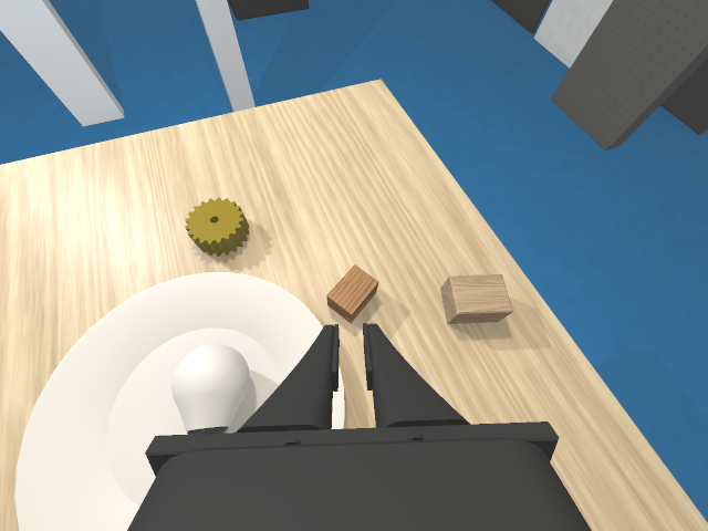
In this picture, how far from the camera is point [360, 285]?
~0.263 m
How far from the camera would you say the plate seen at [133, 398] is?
~0.235 m
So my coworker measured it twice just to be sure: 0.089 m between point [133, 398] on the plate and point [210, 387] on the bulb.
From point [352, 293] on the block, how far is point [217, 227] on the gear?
~0.141 m
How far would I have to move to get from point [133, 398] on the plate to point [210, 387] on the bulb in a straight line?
0.089 m
